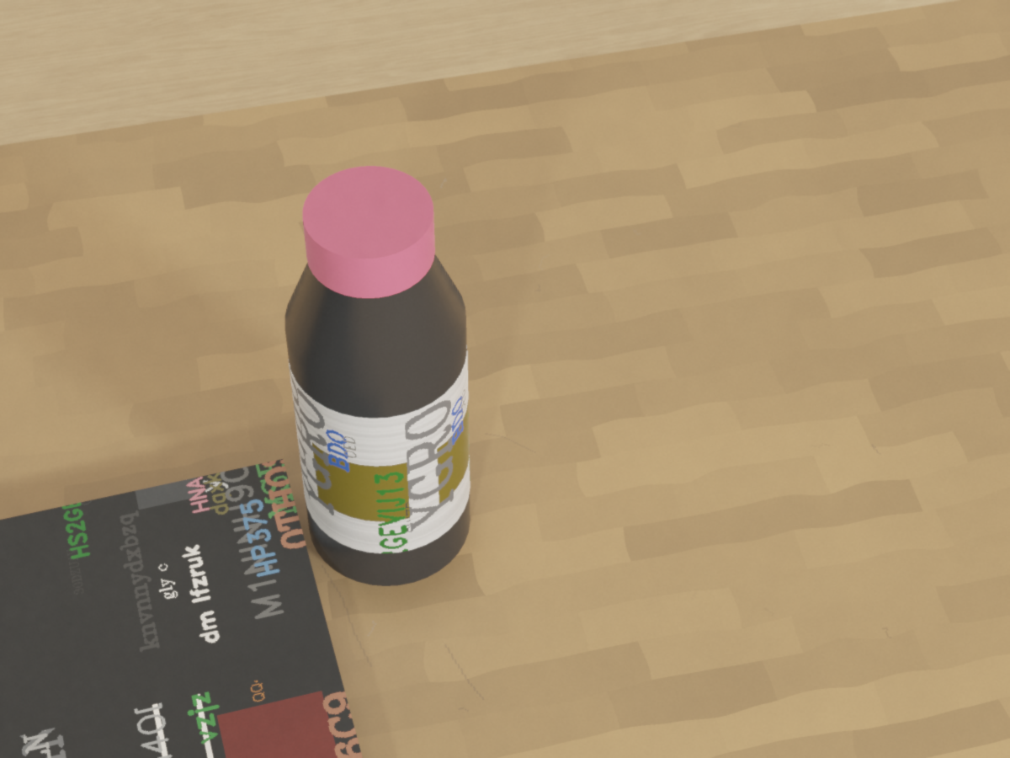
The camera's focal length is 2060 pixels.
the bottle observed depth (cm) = 48
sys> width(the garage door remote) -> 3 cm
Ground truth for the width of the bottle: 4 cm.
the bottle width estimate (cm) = 4
